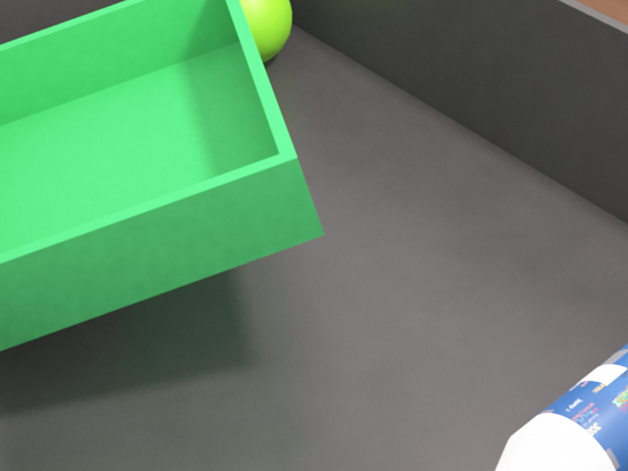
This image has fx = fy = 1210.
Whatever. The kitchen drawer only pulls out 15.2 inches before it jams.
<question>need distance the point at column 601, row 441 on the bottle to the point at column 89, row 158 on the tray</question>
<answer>From the point at column 601, row 441 on the bottle to the point at column 89, row 158 on the tray it is 12.3 inches.</answer>
